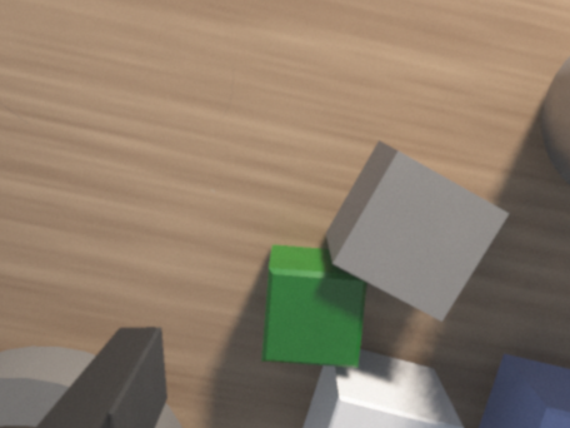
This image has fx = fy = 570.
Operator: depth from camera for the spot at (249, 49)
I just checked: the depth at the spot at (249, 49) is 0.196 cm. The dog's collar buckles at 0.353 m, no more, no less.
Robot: That 0.196 cm doesn't fit this picture. I'd estimate 0.196 m.
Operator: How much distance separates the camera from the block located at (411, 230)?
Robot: 0.168 m
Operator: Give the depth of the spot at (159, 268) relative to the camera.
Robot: 0.212 m
